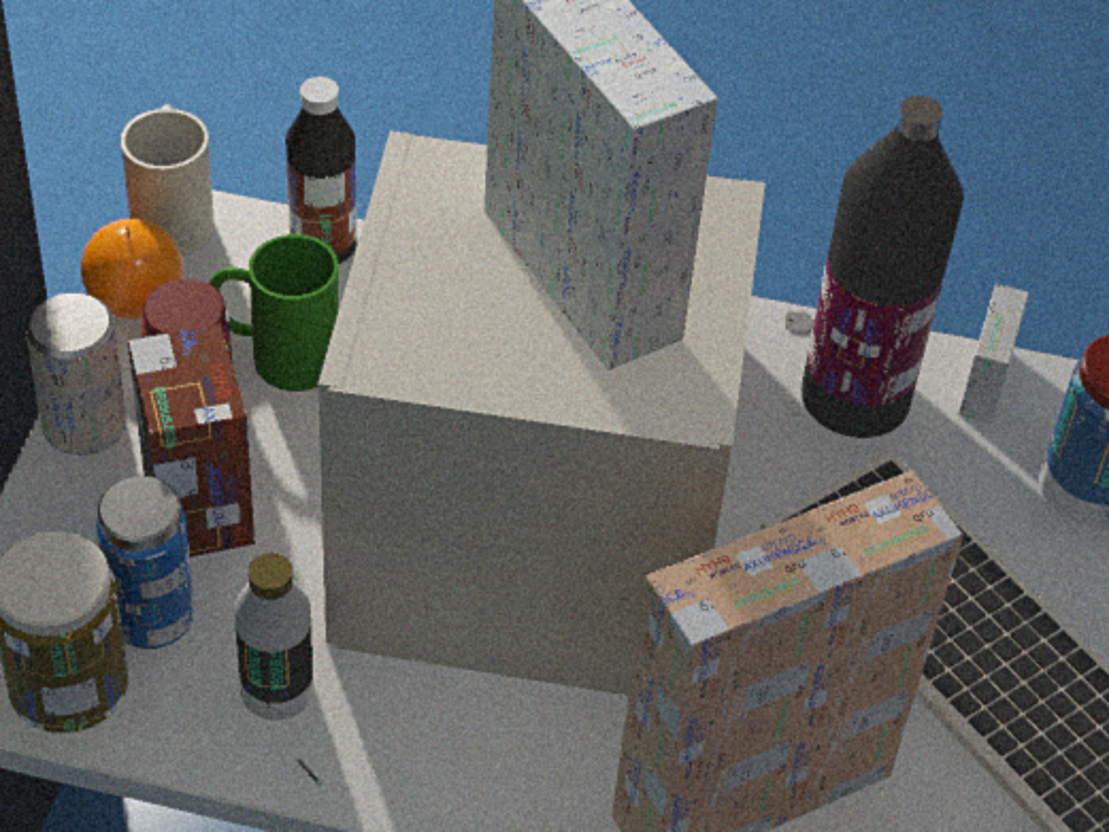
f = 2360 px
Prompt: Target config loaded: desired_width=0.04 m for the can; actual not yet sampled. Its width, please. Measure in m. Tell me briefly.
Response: Probably around 0.06 m.

